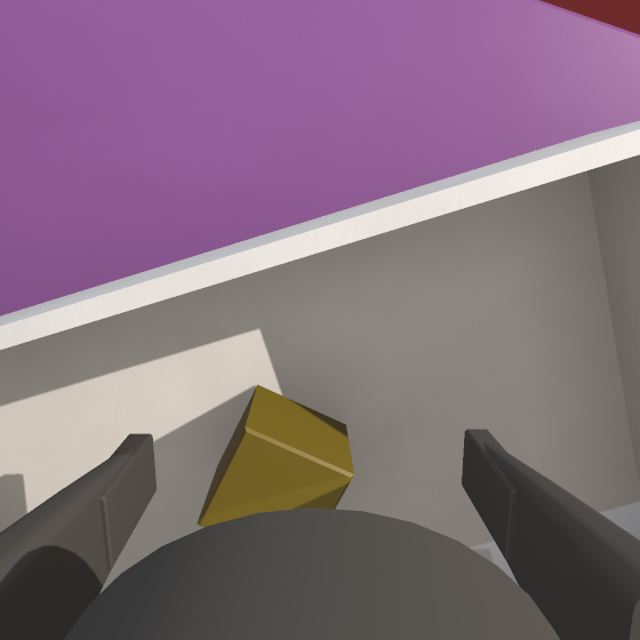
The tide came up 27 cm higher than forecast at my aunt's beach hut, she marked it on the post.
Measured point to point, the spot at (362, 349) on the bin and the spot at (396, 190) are 6.1 cm apart.
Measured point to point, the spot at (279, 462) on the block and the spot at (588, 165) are 11.7 cm apart.
